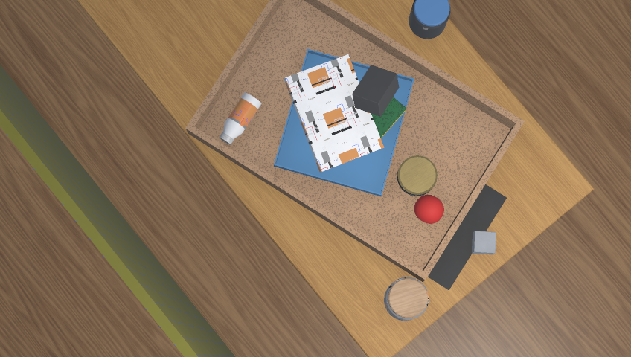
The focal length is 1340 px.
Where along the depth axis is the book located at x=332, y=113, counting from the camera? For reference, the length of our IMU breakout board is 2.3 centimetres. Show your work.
True size ≈ 21.1 cm
Edges: (316, 66), (351, 159)
Size in the image = sqrt((351 - 316)^2 + (159 - 66)^2) = 99 px
Distance from the camera = focal length * true size / size in the image = 1340 * 21.1 / 99 = 285.6 cm
